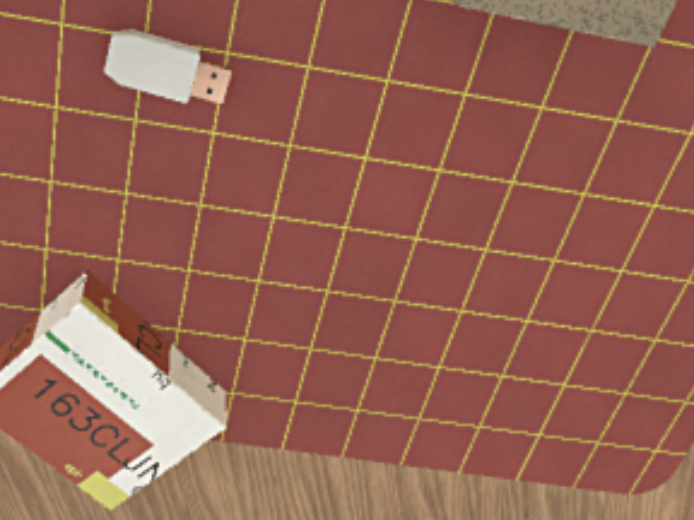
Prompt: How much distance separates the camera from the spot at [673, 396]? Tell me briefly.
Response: Maybe 0.403 m.

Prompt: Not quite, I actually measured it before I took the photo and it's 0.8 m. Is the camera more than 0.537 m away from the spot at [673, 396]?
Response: yes

